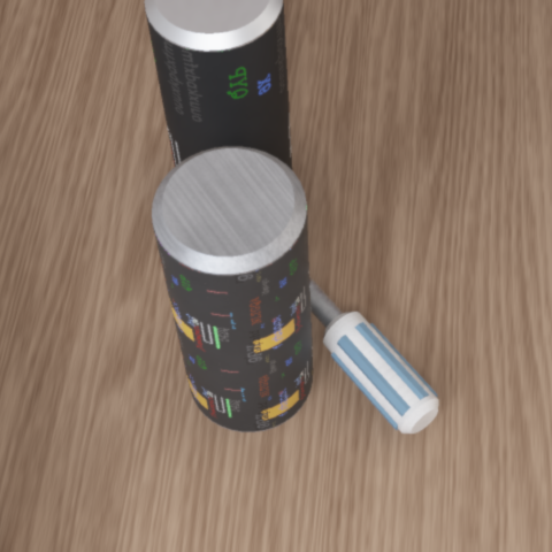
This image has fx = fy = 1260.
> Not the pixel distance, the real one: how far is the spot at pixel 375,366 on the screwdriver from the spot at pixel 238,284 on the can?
11.5 centimetres
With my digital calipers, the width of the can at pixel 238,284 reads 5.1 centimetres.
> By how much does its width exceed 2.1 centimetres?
3 centimetres
